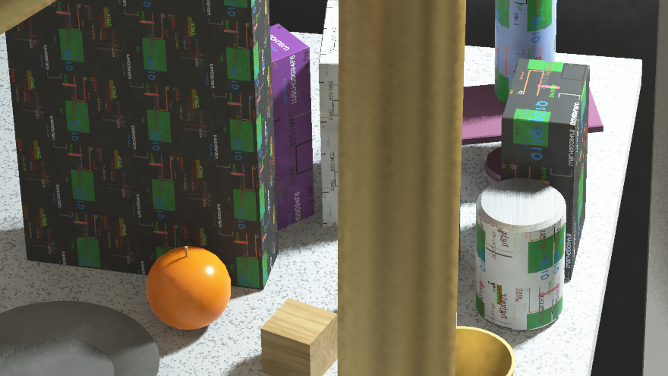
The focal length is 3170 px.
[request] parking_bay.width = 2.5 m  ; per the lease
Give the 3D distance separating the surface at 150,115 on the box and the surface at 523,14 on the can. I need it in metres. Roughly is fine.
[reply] 0.3 m.
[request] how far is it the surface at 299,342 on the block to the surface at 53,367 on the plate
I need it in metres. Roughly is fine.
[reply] 0.2 m.
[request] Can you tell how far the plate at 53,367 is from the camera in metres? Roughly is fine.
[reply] 2.6 m.
